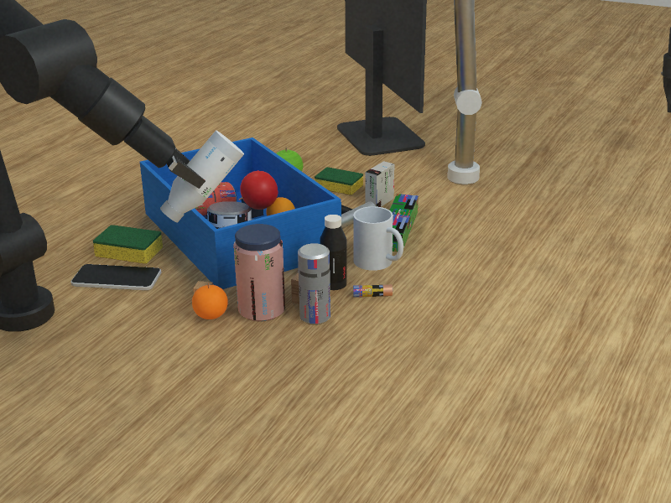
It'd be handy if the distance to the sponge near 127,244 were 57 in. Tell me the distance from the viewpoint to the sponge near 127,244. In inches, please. That's 72.1 in.
